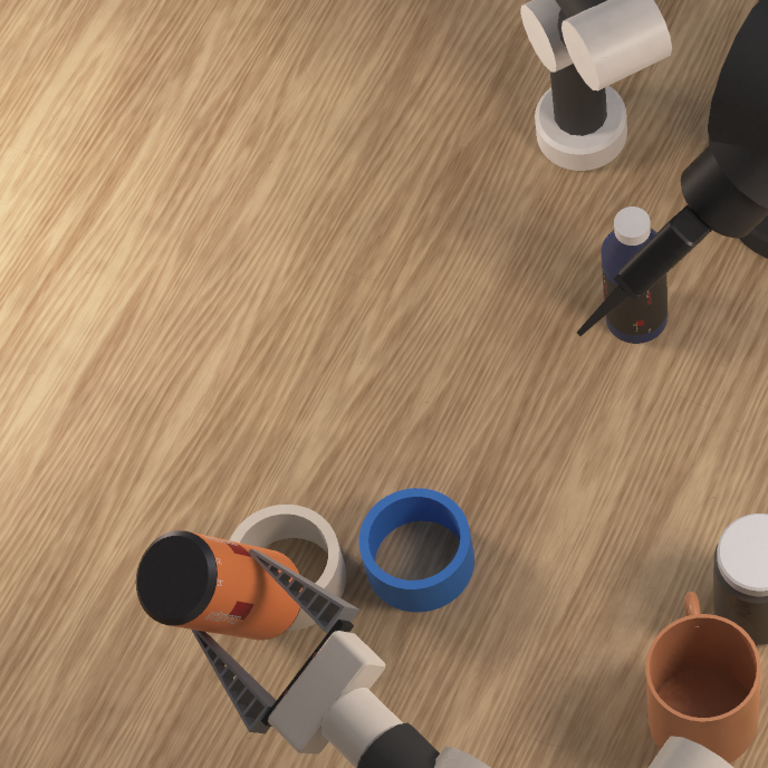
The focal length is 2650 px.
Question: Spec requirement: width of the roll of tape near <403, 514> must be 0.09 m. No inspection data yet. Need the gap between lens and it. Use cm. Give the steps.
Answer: Physical span ≈ 9.0 cm
Opposite edges: (363, 565), (470, 535)
Apparent span = √((470 − 363)² + (565 − 535)²) = 111 px
Distance = focal length × physical span ÷ apparent span = 2650 × 9.0 ÷ 111 = 214.9 cm
